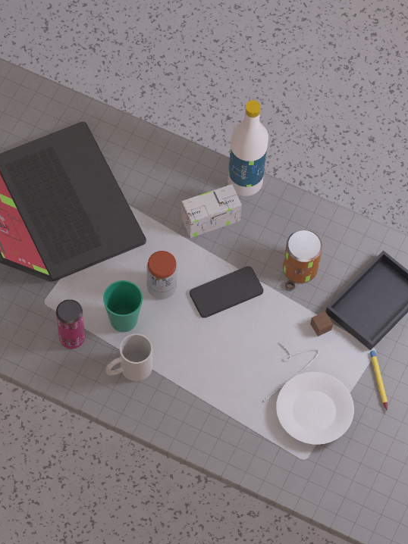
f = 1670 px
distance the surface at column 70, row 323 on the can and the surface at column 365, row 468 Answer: approx. 2.1 ft
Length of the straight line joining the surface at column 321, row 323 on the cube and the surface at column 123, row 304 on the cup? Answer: approx. 1.3 ft
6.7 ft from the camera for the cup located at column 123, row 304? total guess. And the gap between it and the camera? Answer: approx. 11.3 ft
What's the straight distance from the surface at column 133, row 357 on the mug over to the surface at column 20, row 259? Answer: approx. 1 ft
